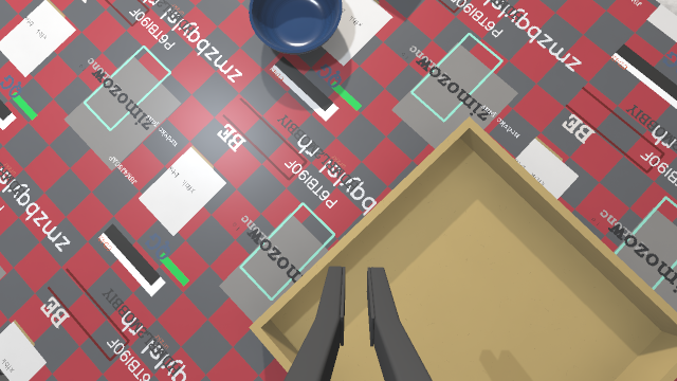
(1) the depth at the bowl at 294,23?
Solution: roughly 33.6 cm
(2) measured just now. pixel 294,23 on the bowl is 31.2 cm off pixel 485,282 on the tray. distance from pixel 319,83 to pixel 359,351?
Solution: roughly 25.9 cm
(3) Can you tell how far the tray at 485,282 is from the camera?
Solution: roughly 29.9 cm
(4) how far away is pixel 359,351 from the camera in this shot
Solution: roughly 29.7 cm
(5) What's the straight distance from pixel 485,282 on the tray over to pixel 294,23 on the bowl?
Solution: 31.2 cm
